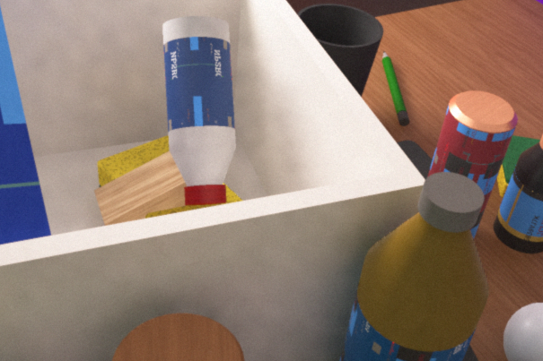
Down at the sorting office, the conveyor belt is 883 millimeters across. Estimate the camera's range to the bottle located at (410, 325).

about 360 millimeters

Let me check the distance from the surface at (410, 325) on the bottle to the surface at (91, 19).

about 365 millimeters

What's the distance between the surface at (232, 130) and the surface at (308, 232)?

about 161 millimeters

